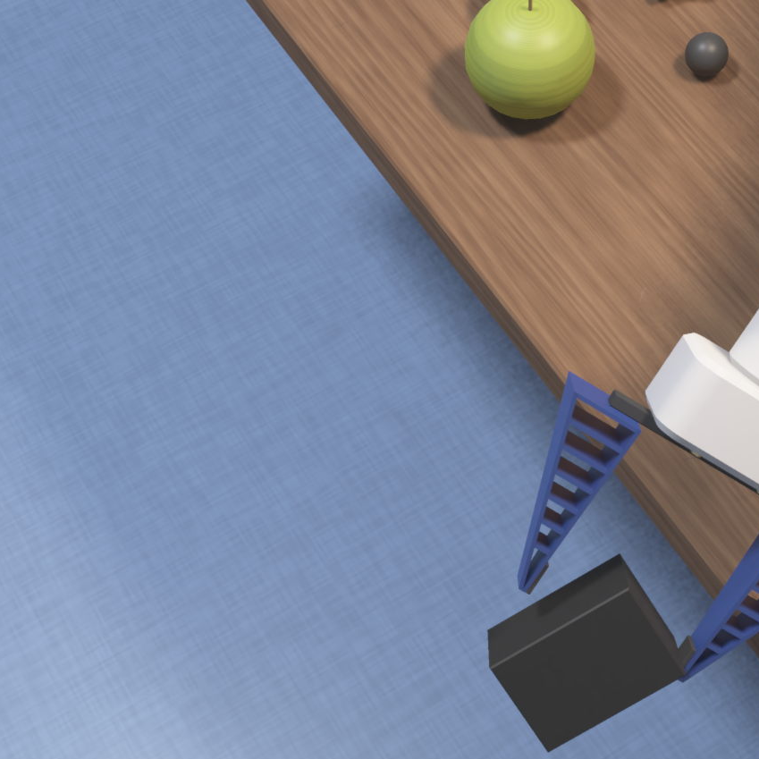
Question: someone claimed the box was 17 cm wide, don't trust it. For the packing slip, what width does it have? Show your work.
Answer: Depth ~ 69.1 cm
Edge pixels: (509, 697), (656, 611)
Size in pixels = sqrt((656 - 509)**2 + (697 - 611)**2) = 170 px
Focal length ~ 1560 px
Physical size = depth * size in pixels / focal length = 69.1 * 170 / 1560 = 7.5 cm
